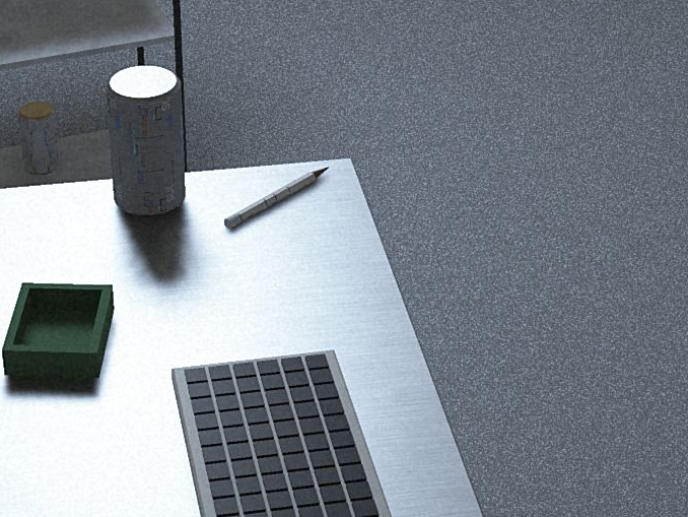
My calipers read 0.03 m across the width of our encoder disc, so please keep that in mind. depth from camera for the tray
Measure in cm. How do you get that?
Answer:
True span ≈ 8.1 cm
Edge pixels: (8, 328), (108, 331)
Span in the image = √((108 - 8)² + (331 - 328)²) = 100 px
Focal length ≈ 1750 px
Depth = focal length · true span / span in the image = 1750 · 8.1 / 100 = 141.8 cm
